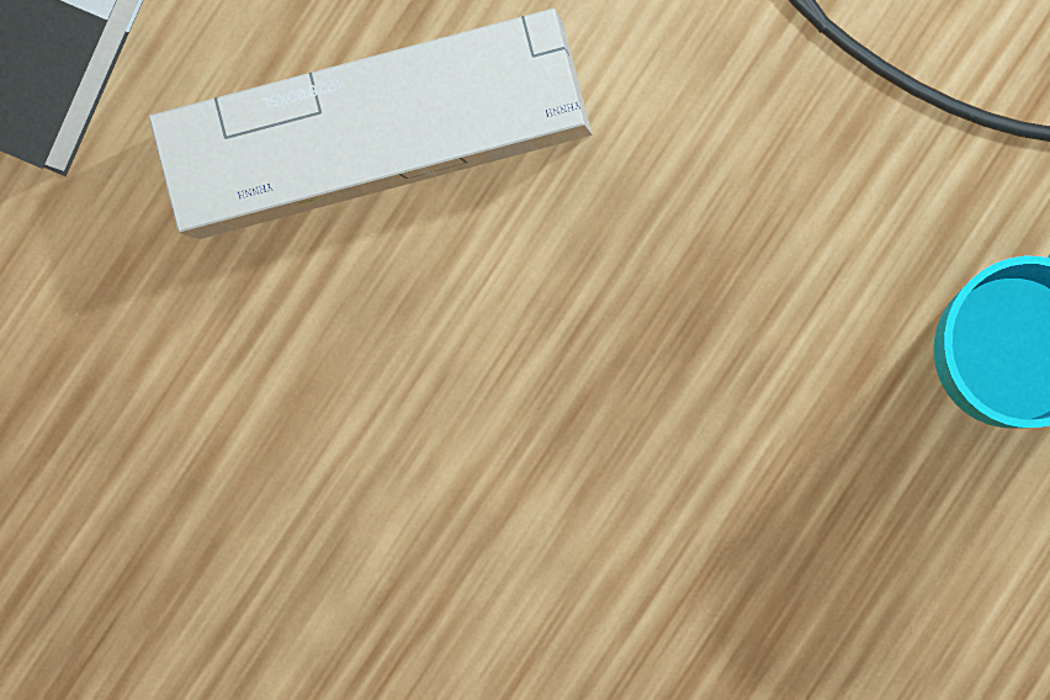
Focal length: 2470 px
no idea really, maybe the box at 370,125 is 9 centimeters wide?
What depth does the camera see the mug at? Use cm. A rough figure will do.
104 centimeters
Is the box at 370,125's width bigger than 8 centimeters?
no
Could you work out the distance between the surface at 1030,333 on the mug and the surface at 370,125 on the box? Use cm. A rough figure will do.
29 centimeters
